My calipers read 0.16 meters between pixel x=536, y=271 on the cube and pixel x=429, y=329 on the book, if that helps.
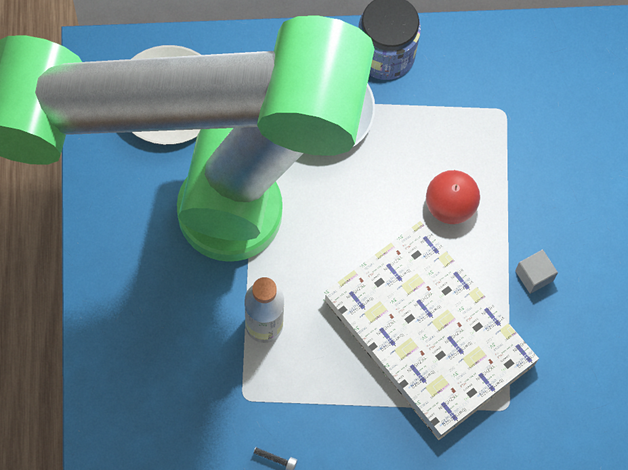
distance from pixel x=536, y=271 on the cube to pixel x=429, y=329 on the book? I get 0.16 meters.
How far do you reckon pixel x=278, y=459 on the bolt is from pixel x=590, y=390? 0.41 meters
